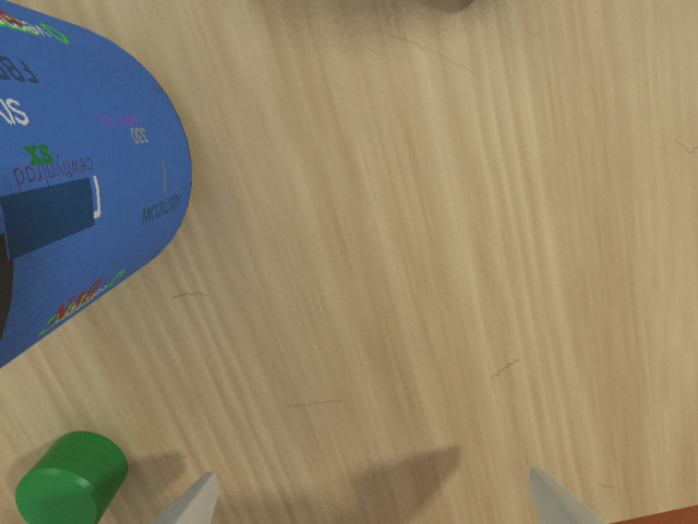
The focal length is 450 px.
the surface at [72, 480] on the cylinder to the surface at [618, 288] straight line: 18.9 centimeters
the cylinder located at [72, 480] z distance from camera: 14.4 centimeters
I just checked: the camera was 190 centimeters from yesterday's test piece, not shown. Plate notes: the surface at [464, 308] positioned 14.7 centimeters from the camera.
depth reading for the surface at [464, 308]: 14.7 centimeters
